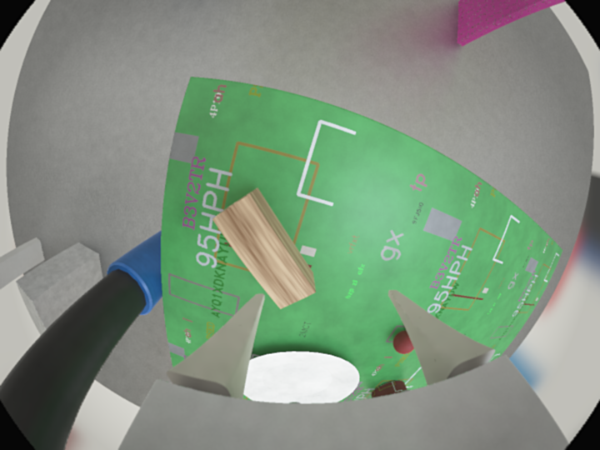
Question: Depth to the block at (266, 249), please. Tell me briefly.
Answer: About 18.8cm.

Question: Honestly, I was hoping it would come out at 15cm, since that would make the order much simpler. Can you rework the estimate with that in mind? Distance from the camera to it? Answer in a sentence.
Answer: Its depth is about 18.8cm.

